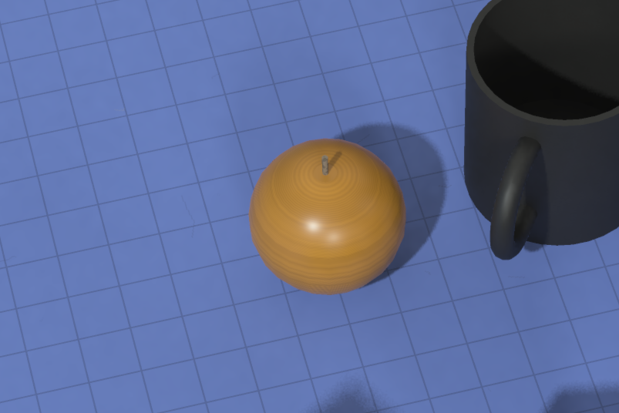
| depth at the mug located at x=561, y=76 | 1280 mm. |
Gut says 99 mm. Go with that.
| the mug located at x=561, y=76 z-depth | 1280 mm. |
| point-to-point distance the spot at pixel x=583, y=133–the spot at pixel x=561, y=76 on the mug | 94 mm. |
